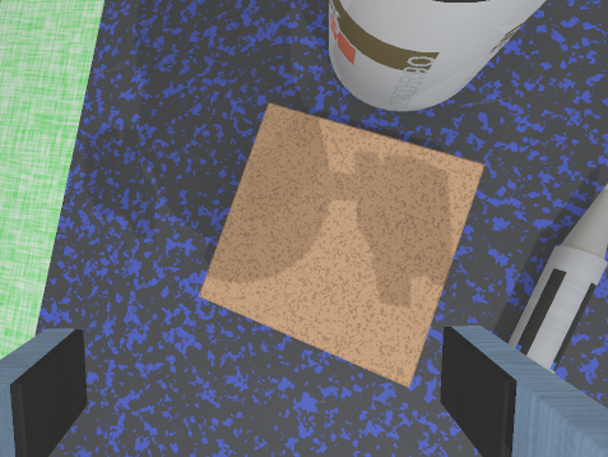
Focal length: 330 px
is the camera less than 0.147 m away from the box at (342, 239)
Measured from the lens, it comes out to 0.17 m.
Nope
